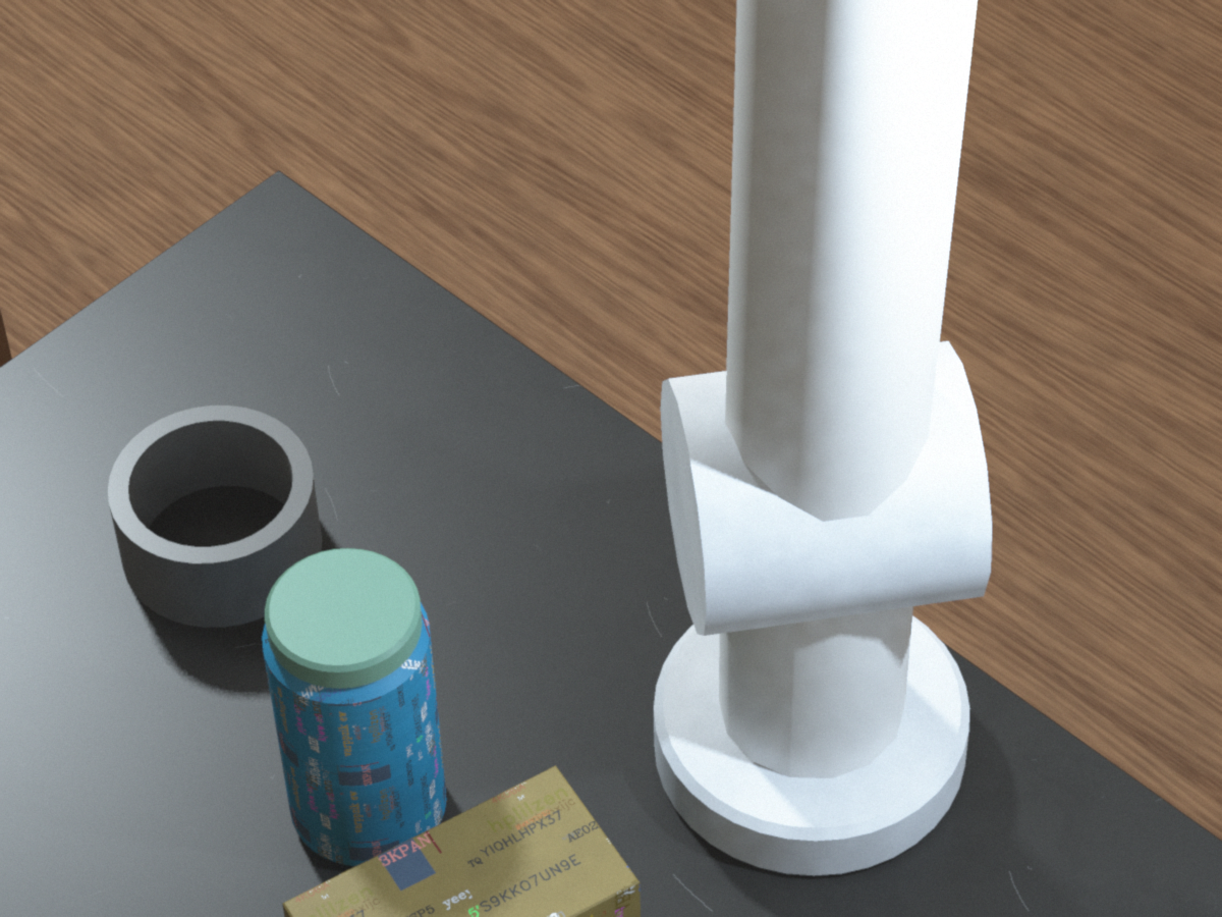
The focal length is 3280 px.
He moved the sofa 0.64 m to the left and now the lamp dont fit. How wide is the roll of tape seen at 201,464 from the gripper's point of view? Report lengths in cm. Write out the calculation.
Distance from the camera ≈ 149.9 cm
Edges: (115, 530), (315, 502)
Apparent span = sqrt((315 - 115)^2 + (530 - 502)^2) = 202 px
Actual span = distance from the camera * apparent span / focal length = 149.9 * 202 / 3280 = 9.2 cm
